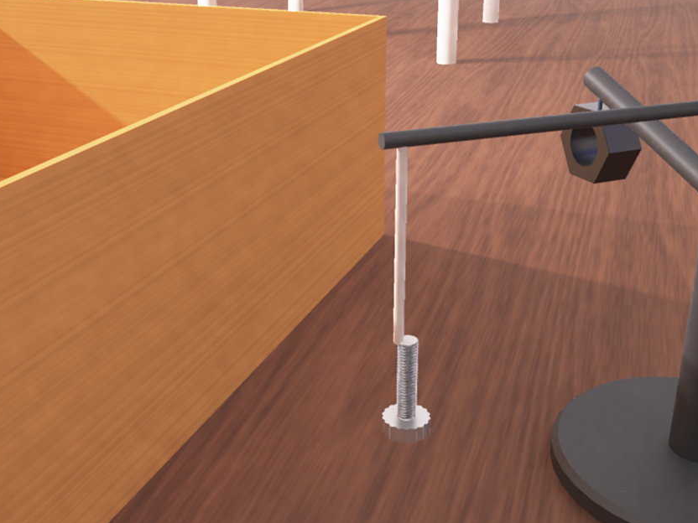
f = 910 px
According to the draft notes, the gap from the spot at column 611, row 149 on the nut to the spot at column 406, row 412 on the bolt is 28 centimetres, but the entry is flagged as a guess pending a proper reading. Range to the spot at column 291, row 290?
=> 56.9 centimetres
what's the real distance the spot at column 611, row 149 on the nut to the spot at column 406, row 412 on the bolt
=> 19.5 centimetres
